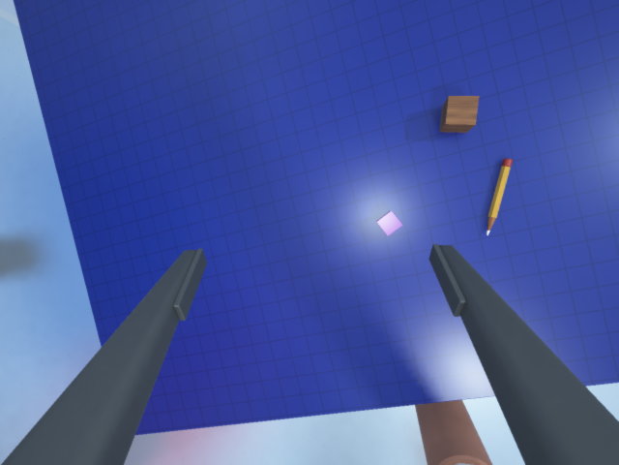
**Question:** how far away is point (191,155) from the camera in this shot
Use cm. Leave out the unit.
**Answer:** 49.8

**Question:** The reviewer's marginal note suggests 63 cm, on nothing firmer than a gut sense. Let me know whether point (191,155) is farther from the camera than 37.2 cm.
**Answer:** Yes.

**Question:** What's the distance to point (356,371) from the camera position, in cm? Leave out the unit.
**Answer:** 46.6

